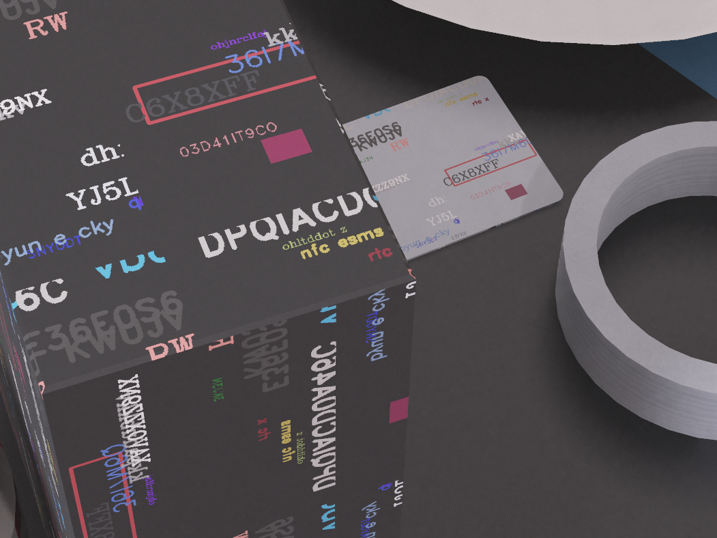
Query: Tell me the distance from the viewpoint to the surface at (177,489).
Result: Approximately 14 inches
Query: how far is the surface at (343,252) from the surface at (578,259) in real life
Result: Approximately 9 inches
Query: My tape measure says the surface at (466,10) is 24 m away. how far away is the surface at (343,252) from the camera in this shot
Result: Approximately 13 inches
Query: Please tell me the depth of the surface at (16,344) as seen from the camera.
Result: Approximately 14 inches
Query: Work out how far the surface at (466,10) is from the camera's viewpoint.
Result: Roughly 24 inches. The 24 m figure must have the wrong number or unit.
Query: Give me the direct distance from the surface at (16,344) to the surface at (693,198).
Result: Approximately 12 inches
